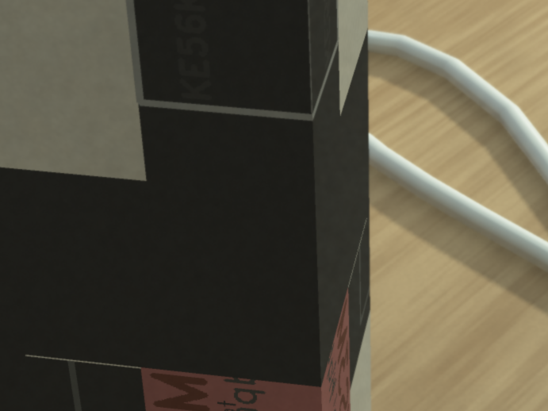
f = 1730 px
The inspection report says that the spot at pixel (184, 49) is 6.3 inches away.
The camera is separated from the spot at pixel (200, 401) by 7.4 inches.
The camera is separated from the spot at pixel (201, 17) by 6.2 inches.
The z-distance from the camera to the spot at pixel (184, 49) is 6.3 inches.
